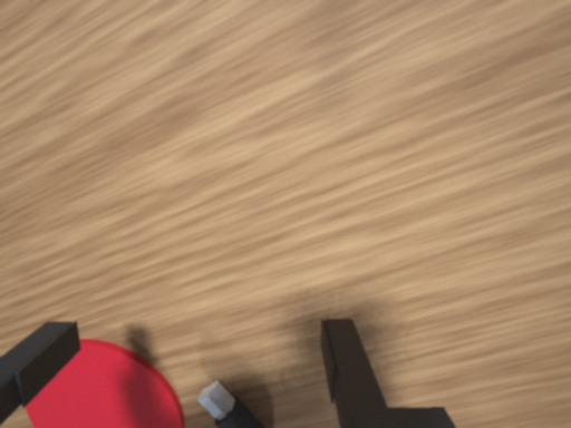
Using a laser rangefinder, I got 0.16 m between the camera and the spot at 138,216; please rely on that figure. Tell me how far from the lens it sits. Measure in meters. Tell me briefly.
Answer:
Based on your figure, 0.16 m.
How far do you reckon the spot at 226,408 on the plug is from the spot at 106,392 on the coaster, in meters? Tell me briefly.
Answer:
It comes to 0.073 m.
